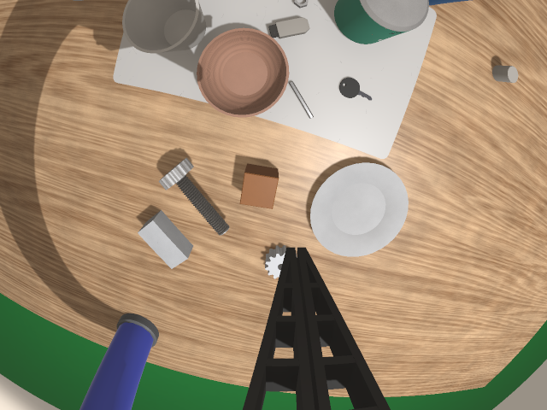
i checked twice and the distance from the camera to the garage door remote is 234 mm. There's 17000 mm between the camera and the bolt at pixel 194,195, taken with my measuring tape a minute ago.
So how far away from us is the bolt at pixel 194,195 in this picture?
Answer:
I think there's been a mix-up: it looks like 356 mm, not 17000 mm.
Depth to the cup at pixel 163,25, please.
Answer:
286 mm
